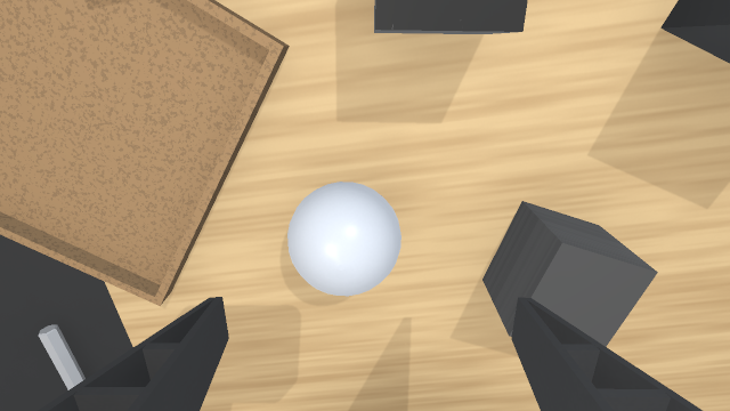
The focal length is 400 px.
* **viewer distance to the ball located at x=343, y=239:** 13.1 centimeters
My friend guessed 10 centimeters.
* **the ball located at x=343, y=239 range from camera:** 13.1 centimeters
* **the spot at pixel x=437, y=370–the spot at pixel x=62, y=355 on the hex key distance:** 18.6 centimeters
